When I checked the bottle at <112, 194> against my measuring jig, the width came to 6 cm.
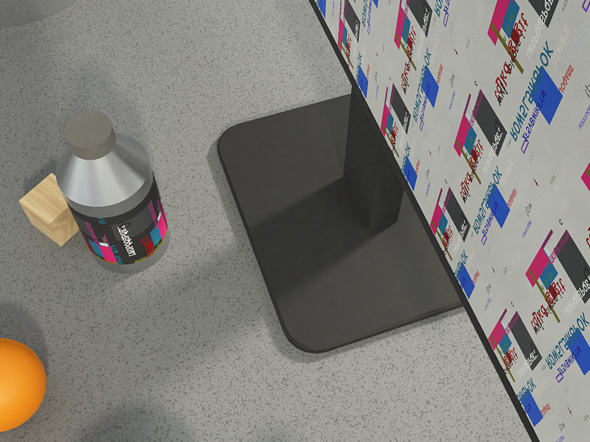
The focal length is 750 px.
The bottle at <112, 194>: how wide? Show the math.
Physical size = 6.0 cm (as stated)
Answer: 6.0 cm
